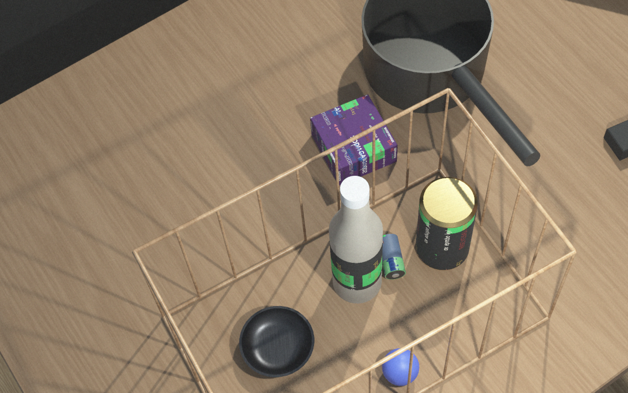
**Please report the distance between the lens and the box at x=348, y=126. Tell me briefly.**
Maybe 1.329 m.

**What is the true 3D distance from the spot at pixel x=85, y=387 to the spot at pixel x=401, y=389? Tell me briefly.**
Close to 0.37 m.

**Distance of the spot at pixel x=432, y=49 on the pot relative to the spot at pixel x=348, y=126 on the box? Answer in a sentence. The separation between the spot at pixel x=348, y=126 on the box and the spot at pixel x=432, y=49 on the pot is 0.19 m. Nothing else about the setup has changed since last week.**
The answer is 0.19 m.

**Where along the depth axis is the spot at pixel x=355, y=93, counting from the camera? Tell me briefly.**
Depth: 1.392 m.

